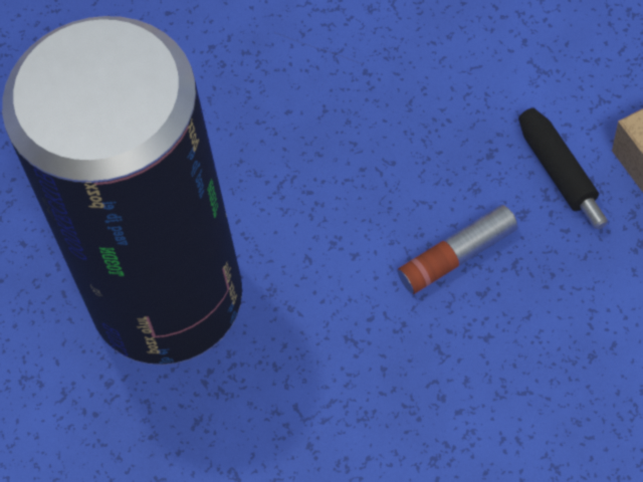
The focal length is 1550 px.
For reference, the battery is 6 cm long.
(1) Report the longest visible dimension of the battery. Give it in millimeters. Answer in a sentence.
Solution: The overall length of the battery works out to 60 millimeters.
